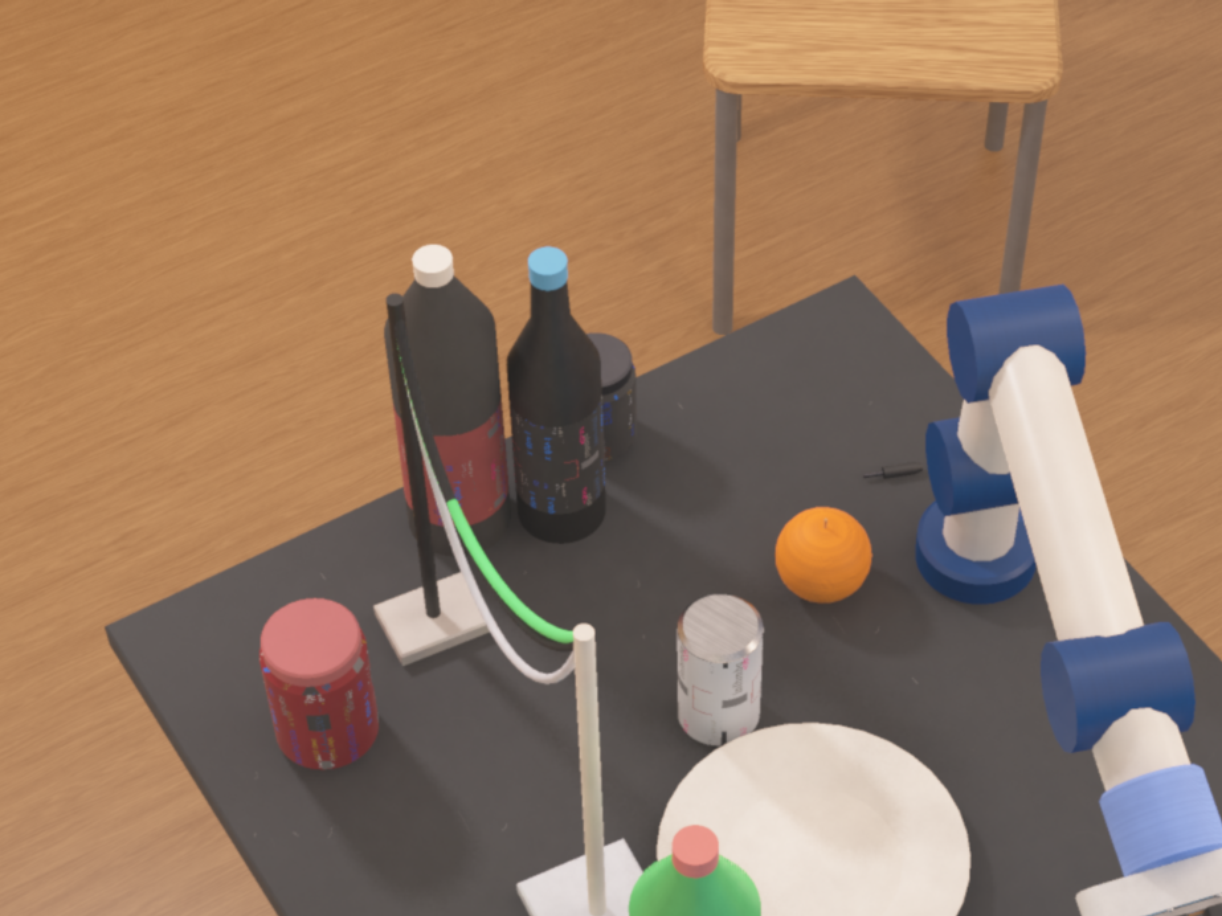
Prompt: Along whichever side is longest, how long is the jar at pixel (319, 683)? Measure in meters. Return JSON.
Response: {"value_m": 0.14}

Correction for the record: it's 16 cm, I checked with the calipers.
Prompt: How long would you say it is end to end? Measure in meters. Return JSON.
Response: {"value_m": 0.16}

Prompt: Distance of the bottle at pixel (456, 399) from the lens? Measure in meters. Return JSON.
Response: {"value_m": 2.31}

